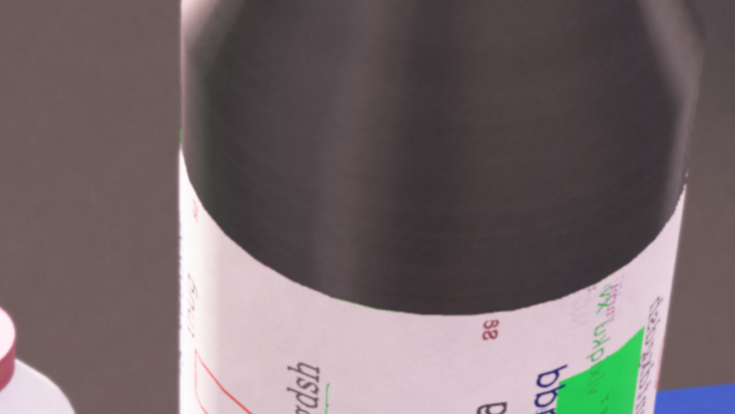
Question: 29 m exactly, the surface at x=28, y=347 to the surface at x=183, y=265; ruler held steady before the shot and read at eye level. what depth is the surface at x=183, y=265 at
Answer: around 0.419 m

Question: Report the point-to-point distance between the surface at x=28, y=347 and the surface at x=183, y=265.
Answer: It looks closer to 1.563 m, so I'd double-check that 29 m.

